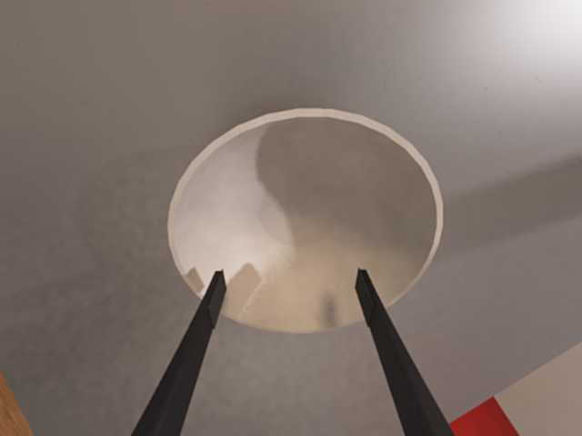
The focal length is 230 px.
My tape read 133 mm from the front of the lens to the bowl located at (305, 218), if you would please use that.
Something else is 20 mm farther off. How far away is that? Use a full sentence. It works out to 153 mm.
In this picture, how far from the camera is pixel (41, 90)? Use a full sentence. Pixel (41, 90) sits 100 mm from the camera.
